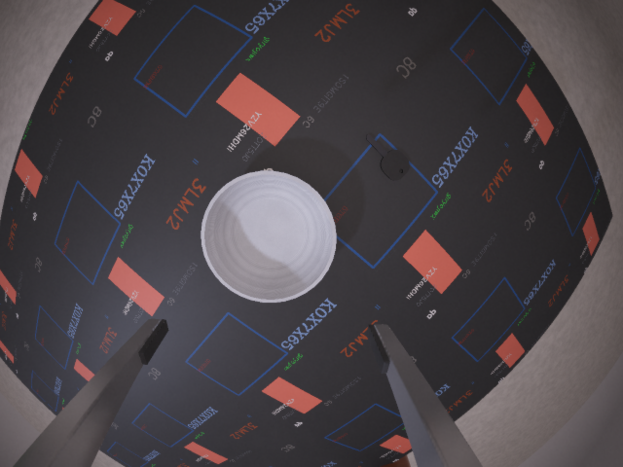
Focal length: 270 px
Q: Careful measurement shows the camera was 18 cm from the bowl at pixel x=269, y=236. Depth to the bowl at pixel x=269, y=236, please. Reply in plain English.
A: 18 cm from the camera.
